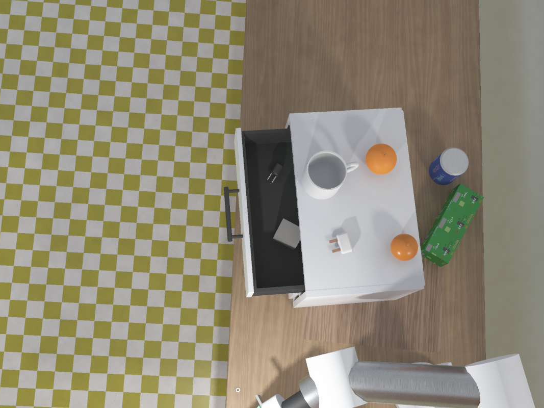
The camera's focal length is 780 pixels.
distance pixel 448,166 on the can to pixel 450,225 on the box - 15 cm
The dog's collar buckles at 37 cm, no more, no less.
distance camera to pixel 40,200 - 263 cm
